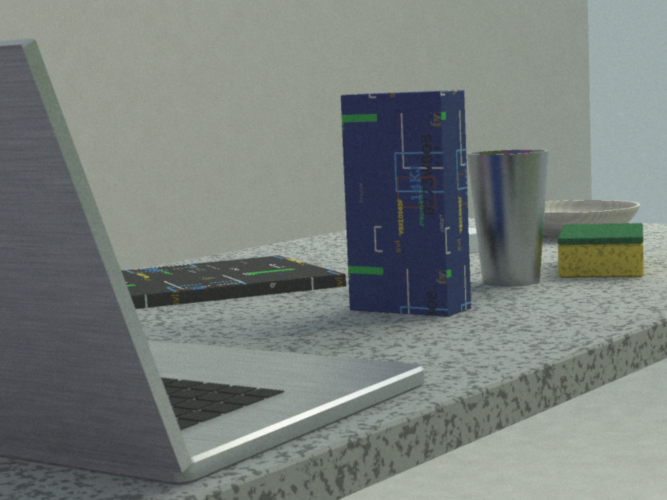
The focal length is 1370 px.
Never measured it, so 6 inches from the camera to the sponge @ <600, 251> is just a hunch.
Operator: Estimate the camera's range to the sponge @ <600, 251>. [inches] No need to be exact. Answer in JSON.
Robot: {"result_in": 47}
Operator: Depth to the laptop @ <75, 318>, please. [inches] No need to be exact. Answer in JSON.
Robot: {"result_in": 24}
